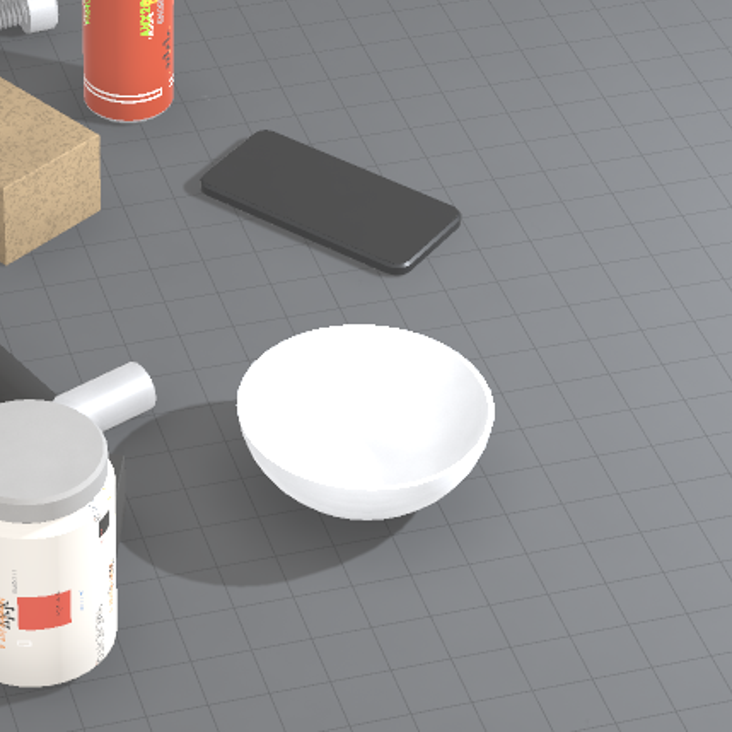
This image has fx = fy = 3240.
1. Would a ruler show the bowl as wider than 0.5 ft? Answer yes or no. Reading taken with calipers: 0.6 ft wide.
Yes.
